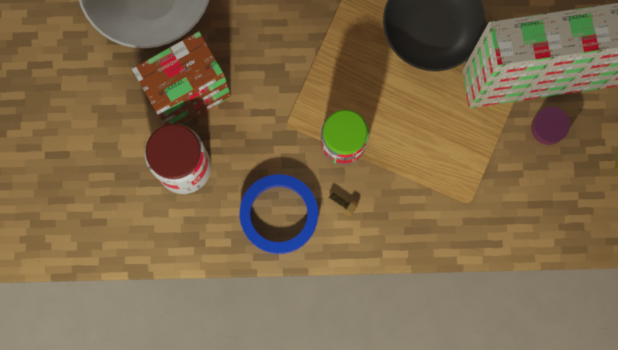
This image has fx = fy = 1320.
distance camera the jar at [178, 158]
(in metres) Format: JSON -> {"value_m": 1.63}
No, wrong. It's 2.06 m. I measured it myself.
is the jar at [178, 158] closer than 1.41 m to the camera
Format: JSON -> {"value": false}
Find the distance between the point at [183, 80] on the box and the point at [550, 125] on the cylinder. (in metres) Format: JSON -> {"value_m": 0.63}
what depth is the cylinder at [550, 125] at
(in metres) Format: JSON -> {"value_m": 2.22}
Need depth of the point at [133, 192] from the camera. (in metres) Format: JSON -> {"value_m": 2.24}
